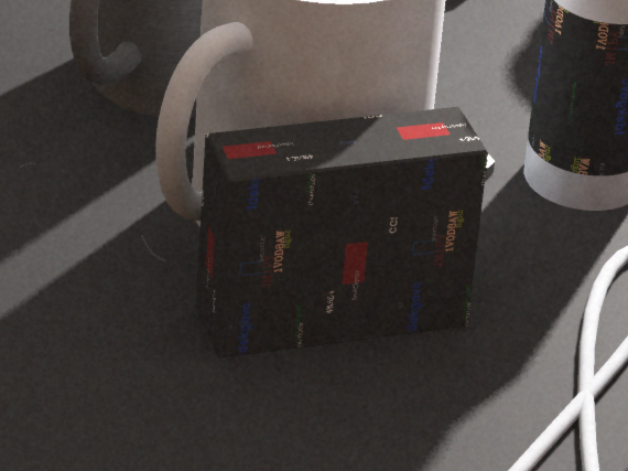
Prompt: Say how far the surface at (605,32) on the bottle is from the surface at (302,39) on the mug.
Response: It's about 0.118 metres.

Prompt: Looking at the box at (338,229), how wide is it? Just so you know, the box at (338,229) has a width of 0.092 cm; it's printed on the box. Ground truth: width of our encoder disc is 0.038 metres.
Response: About 0.092 metres, going by the photo. Is 0.092 cm a typo?

